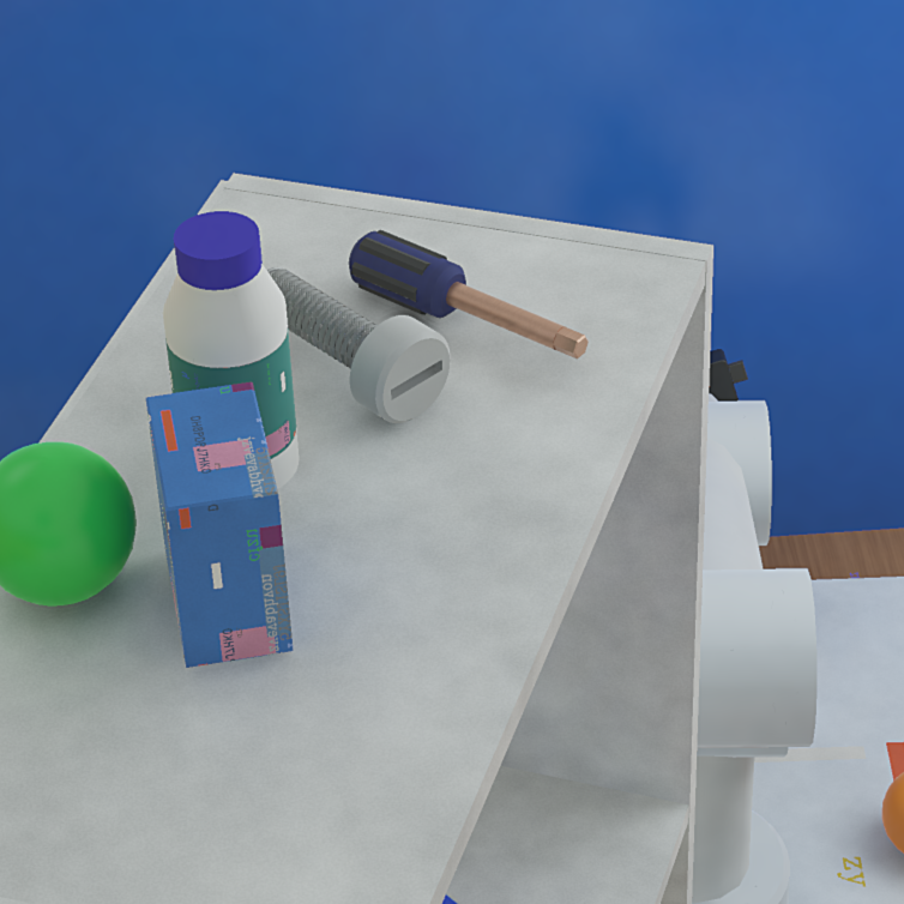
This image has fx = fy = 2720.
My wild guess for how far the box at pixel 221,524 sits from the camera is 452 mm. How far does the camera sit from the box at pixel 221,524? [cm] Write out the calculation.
Real size ≈ 3.8 cm
Edge pixels: (164, 532), (280, 516)
Size in pixels = sqrt((280 - 164)^2 + (532 - 516)^2) = 117 px
Depth = focal length * real size / size in pixels = 2720 * 3.8 / 117 = 88.3 cm
